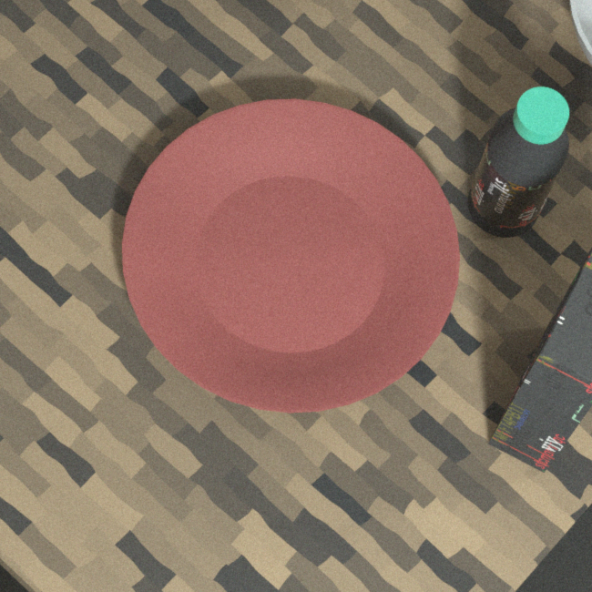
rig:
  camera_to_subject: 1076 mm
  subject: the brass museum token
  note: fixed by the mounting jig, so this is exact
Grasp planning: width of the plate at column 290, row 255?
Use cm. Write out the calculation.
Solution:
Depth ≈ 111.8 cm
Edge pixels: (122, 255), (459, 255)
Apparent span = 459 − 122 = 337 px
Focal length ≈ 1860 px
Real span = depth × apparent span / focal length = 111.8 × 337 / 1860 = 20.3 cm
